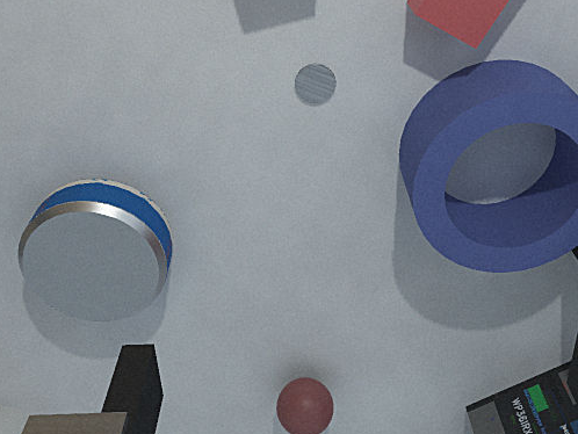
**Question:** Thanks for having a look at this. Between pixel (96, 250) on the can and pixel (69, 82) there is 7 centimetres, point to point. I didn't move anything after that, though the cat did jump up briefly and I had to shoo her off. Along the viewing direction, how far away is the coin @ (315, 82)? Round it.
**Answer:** 28 centimetres

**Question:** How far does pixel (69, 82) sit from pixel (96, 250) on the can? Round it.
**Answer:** 7 centimetres

